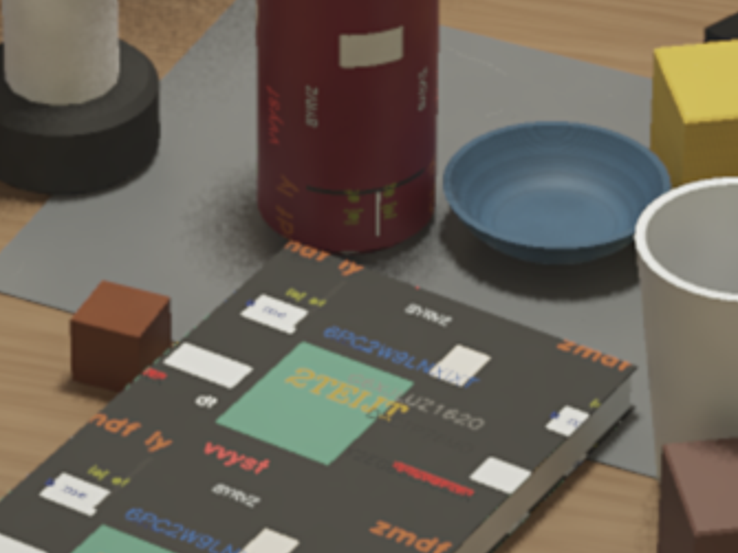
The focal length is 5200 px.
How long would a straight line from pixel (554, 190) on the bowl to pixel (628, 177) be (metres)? Close to 0.03 m.
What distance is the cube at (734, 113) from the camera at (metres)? It's 2.03 m away.
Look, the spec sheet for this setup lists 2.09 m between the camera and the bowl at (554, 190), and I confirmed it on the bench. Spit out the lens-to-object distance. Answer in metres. Using the given value, 2.09 m.
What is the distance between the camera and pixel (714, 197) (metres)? 1.91 m.
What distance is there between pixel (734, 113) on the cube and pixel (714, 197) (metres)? I get 0.14 m.
